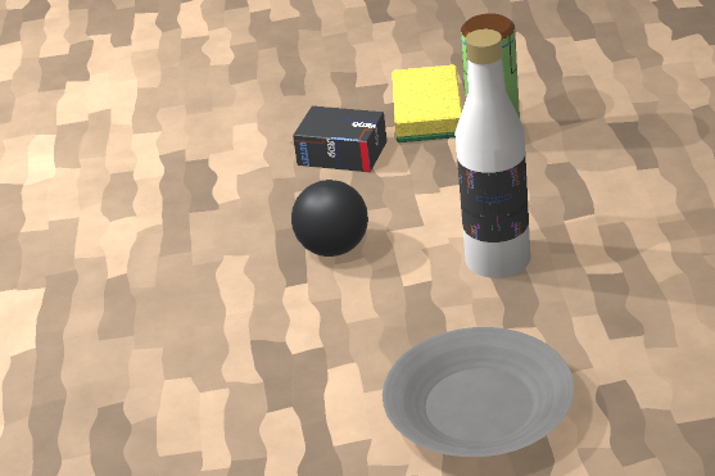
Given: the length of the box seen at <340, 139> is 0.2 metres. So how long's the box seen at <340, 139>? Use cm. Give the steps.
Physical span ≈ 20.0 cm, as given
There's nothing to calculate: the length is 20.0 cm.
